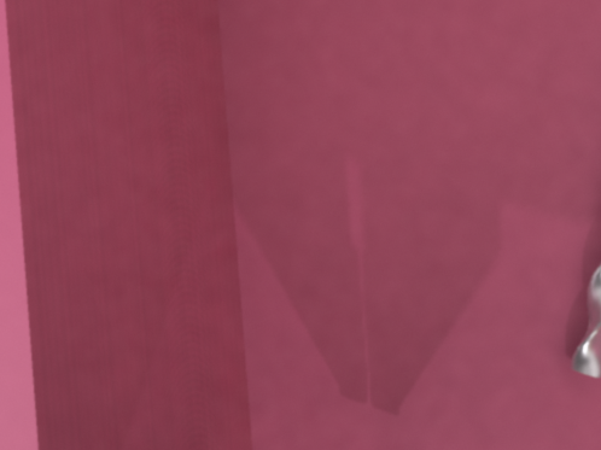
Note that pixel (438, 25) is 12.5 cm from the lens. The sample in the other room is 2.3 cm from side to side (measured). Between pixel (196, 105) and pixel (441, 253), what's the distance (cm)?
approx. 5.7 cm
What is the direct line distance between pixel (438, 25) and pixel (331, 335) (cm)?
approx. 6.7 cm
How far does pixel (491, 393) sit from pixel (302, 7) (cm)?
approx. 8.9 cm
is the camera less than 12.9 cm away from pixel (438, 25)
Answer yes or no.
yes
